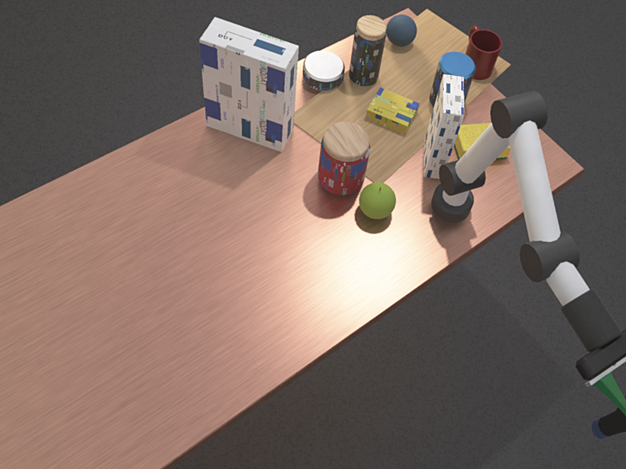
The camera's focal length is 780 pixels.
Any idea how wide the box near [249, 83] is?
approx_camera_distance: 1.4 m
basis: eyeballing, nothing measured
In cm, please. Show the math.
Depth ≈ 138.1 cm
Endpoints: (202, 68), (294, 100)
Apparent span = √((294 − 202)² + (100 − 68)²) = 97 px
Physical span = depth × apparent span / focal length = 138.1 × 97 / 780 = 17.2 cm
